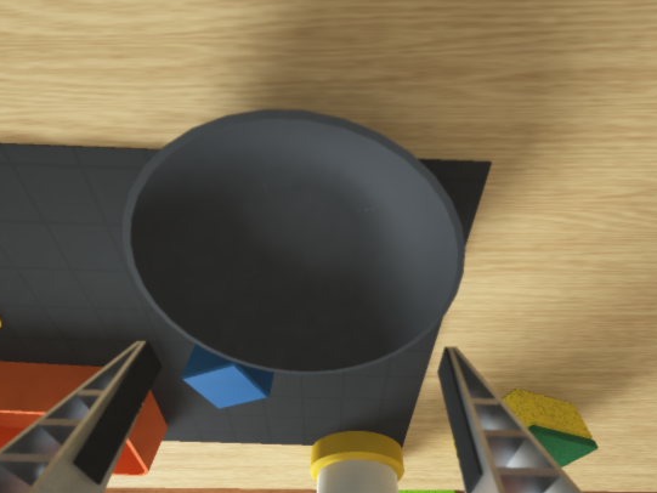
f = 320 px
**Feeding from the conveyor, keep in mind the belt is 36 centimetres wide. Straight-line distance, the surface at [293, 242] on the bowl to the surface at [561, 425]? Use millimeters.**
247

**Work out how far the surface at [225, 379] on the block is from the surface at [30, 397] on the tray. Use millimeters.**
155

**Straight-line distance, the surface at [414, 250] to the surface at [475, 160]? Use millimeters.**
51

